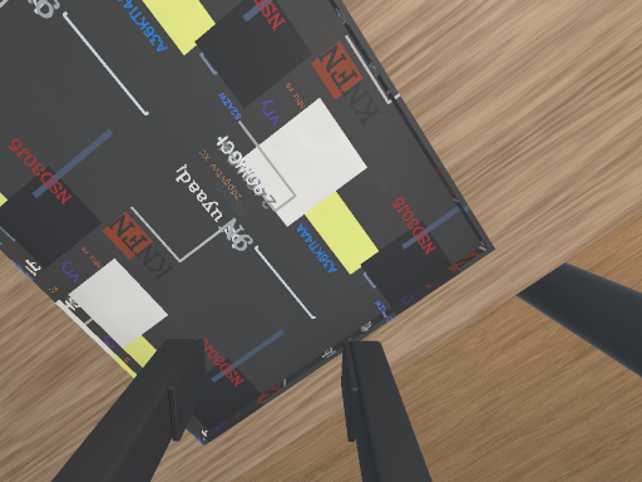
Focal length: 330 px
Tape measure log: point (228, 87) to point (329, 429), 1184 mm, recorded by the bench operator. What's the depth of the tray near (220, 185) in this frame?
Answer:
203 mm.
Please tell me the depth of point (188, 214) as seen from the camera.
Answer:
206 mm.
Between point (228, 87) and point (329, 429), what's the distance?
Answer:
1184 mm.
